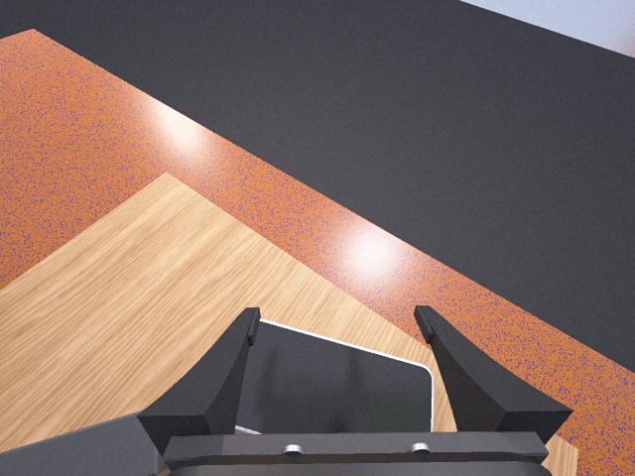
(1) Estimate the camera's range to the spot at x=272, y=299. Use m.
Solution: 0.22
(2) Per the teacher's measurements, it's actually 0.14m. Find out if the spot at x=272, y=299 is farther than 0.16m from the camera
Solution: No
